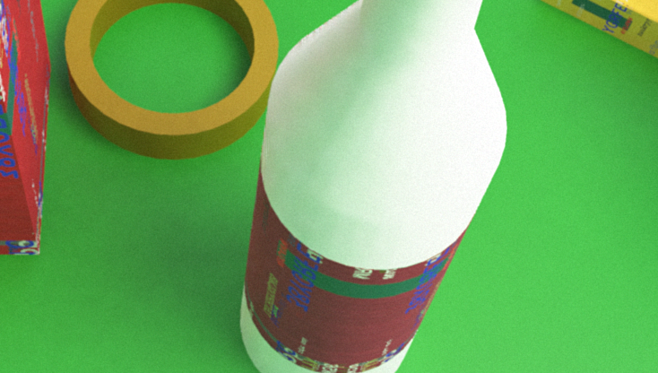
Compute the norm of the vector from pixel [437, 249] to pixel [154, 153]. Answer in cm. 21.1 cm
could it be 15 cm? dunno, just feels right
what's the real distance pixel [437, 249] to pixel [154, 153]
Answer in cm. 21.1 cm
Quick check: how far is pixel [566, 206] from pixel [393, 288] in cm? 19.5 cm
